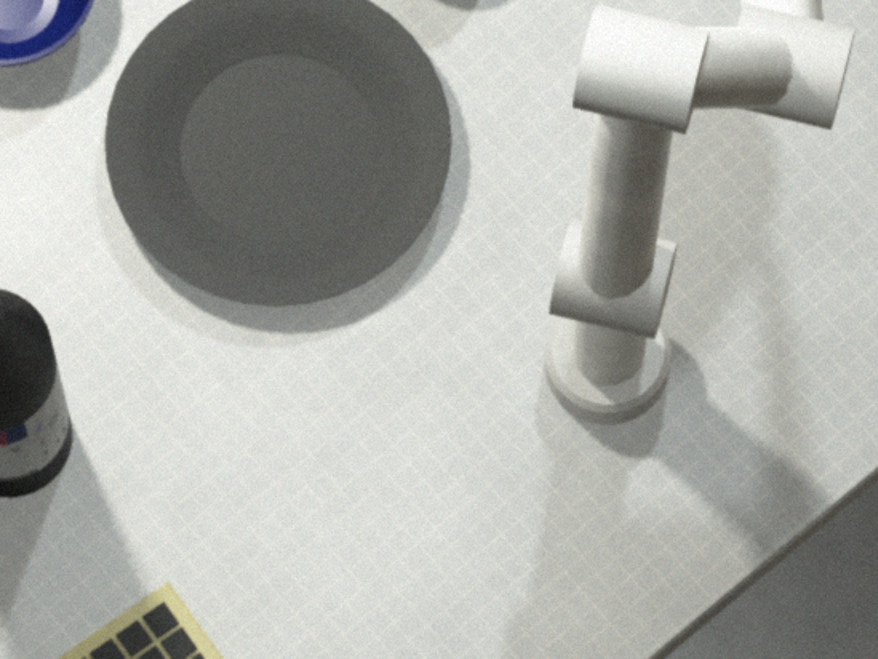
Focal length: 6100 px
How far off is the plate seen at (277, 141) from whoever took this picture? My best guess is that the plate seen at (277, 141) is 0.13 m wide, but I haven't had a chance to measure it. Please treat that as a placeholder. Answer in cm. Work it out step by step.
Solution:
True size ≈ 20.9 cm
Edge pixels: (158, 261), (397, 22)
Size in pixels = √((397 − 158)² + (261 − 22)²) = 338 px
Distance from the camera = focal length × true size / size in pixels = 6100 × 20.9 / 338 = 377.2 cm
